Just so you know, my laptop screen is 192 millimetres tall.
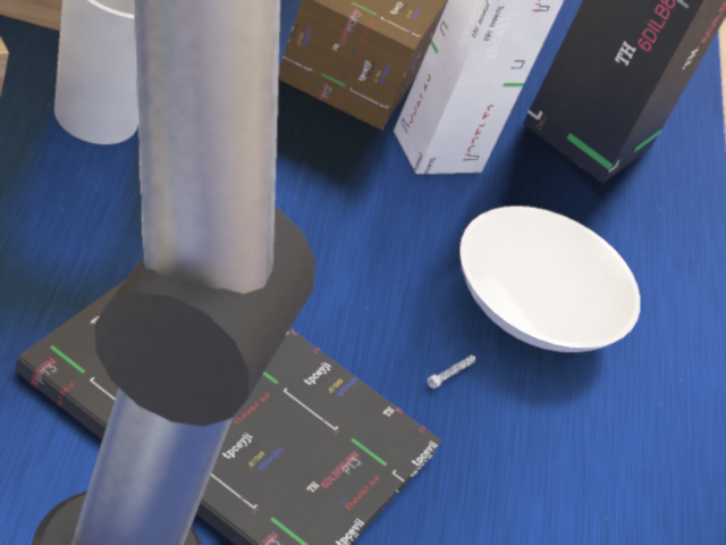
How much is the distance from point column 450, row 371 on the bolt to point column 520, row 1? The straight-line distance between point column 450, row 371 on the bolt and point column 520, row 1 is 206 millimetres.
